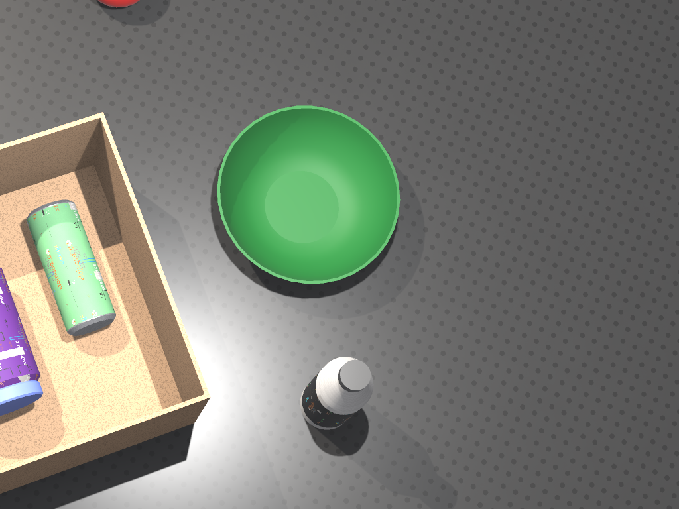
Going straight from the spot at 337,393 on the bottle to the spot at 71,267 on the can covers 0.3 m.
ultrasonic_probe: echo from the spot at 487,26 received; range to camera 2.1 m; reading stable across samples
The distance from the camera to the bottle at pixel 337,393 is 1.8 m.
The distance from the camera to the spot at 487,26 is 2.1 m.
